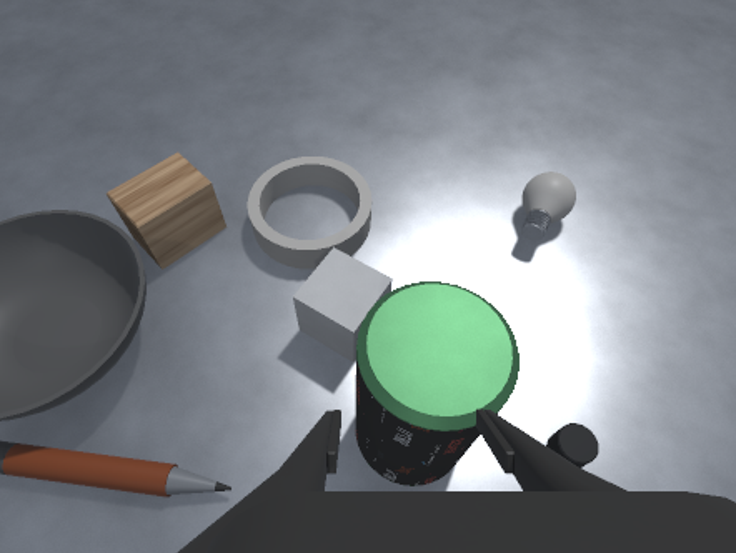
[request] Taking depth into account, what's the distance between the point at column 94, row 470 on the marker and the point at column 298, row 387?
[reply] approximately 12.3 cm
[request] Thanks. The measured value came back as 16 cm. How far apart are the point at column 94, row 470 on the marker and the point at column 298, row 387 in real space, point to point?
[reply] 16 cm
